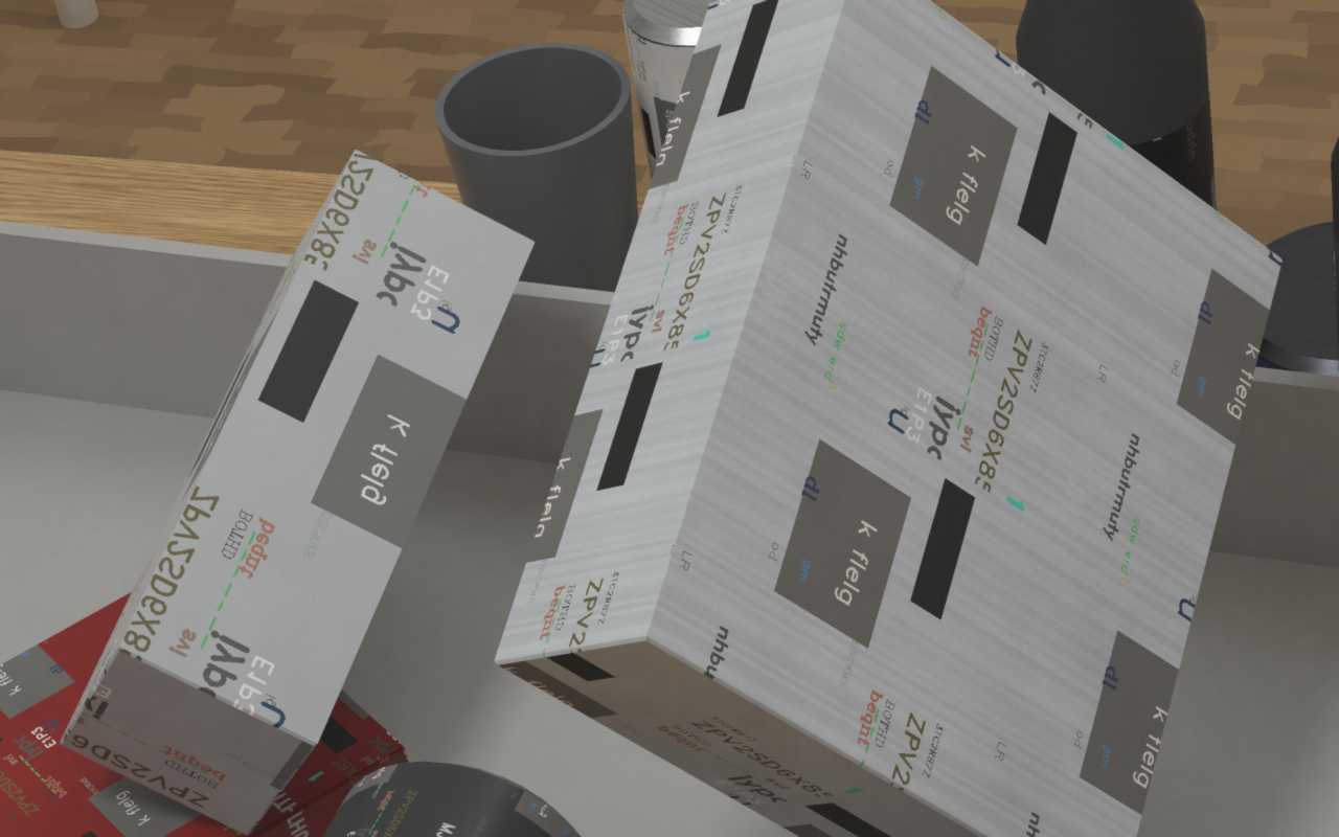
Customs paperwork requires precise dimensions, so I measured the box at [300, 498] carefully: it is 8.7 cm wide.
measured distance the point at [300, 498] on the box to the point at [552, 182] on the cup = 25.1 cm
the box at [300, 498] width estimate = 8.7 cm
